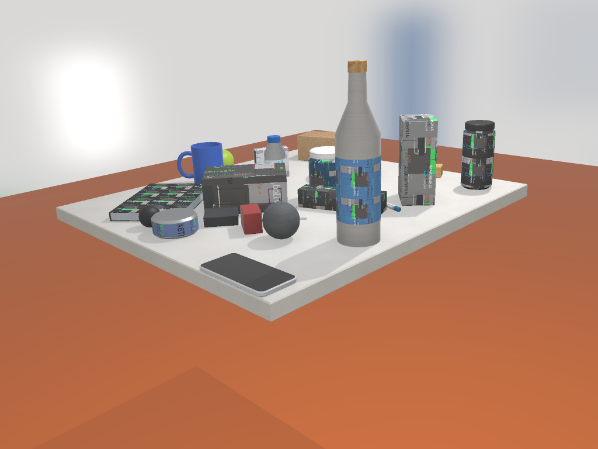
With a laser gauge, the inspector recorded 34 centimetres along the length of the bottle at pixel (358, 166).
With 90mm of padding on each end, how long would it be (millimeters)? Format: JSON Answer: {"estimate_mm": 520}
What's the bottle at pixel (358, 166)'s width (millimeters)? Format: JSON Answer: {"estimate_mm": 82}
